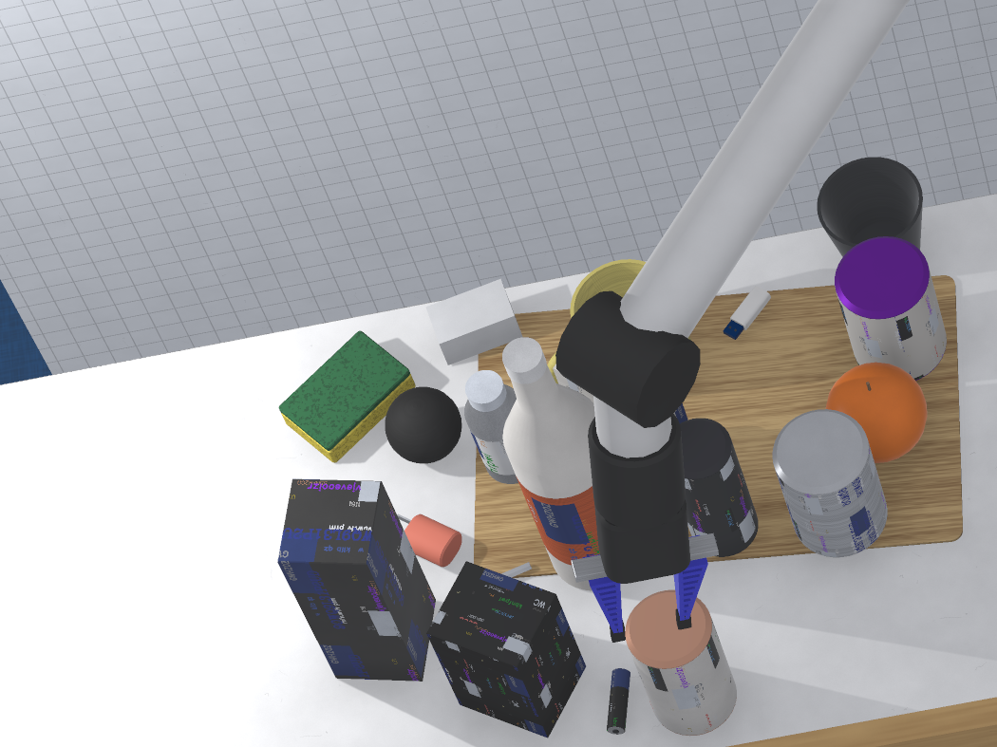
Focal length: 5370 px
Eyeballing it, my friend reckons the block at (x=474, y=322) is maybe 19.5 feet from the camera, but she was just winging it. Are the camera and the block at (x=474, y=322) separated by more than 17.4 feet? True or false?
False.
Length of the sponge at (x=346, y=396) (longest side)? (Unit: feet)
0.3 feet.
